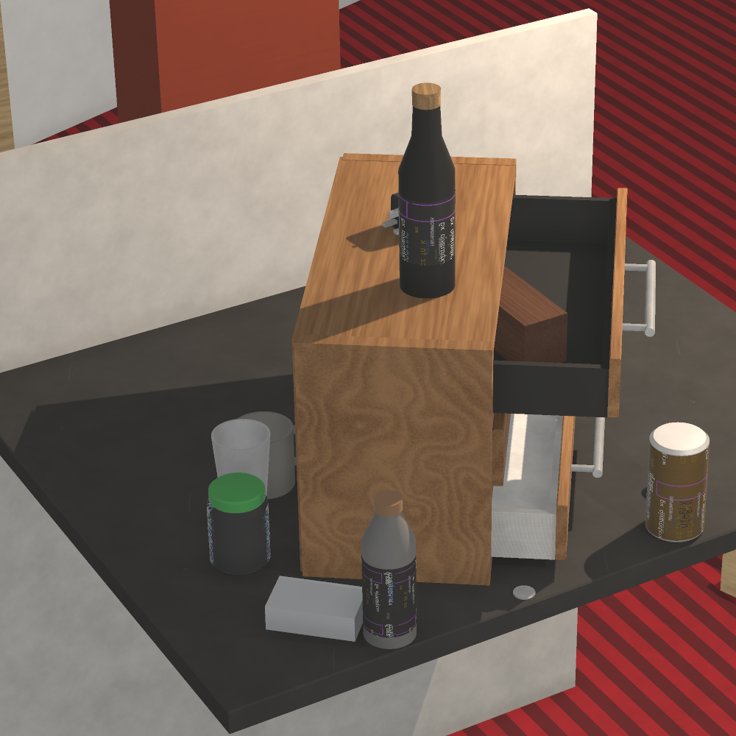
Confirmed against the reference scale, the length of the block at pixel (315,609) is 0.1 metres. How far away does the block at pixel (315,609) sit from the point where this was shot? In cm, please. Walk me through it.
Physical size = 10.0 cm (your figure)
Edges: (267, 602), (362, 614)
Size in the image = √((362 − 267)² + (614 − 602)²) = 96 px
Focal length ≈ 2480 px
Distance from the camera = focal length × physical size / size in the image = 2480 × 10.0 / 96 = 258.3 cm
